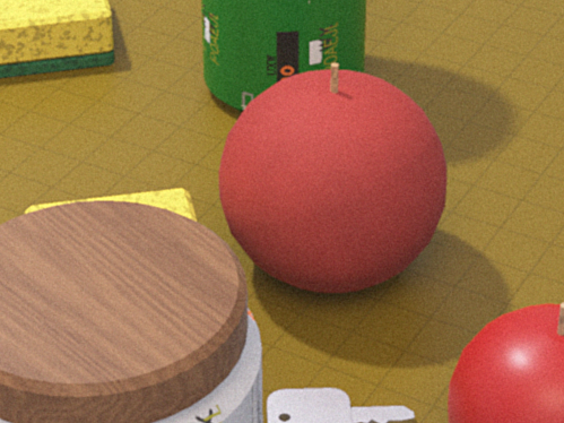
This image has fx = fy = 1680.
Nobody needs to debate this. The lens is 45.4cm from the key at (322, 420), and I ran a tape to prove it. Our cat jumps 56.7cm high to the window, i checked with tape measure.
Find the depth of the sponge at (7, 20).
59.2cm

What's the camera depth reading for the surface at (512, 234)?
52.6cm

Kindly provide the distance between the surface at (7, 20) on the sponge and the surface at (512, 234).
19.6cm

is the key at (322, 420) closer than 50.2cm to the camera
Yes

